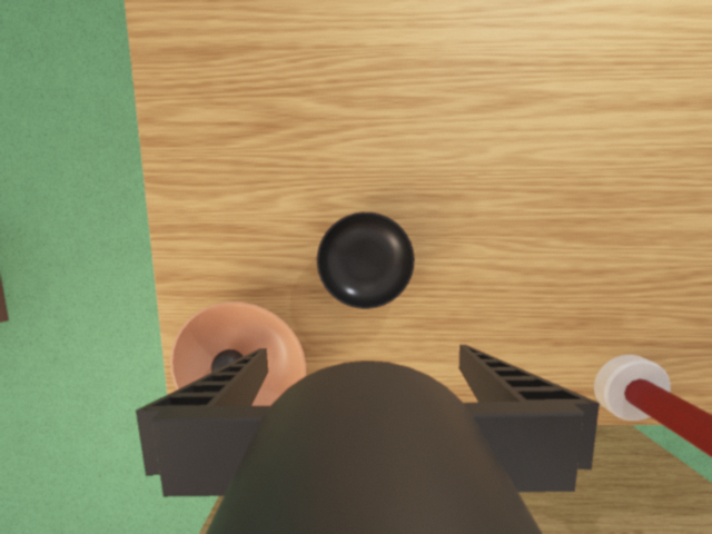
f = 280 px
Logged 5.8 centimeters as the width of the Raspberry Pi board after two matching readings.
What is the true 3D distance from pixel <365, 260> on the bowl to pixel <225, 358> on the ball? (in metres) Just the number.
0.226

